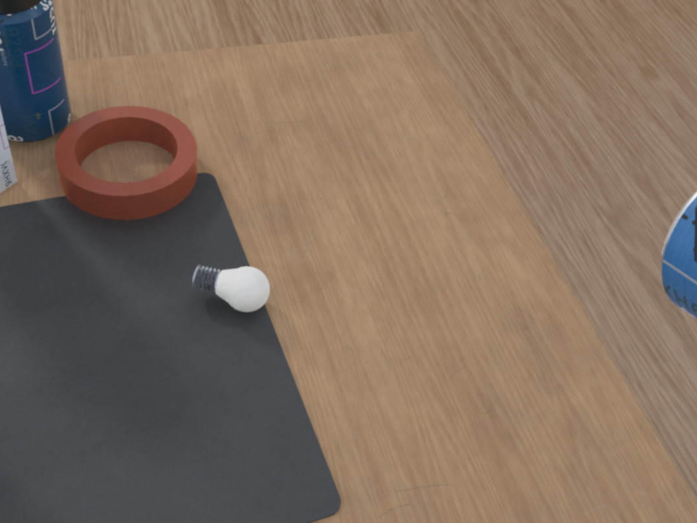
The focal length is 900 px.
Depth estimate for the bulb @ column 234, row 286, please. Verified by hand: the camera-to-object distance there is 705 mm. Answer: 705 mm
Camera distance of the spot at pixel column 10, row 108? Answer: 806 mm
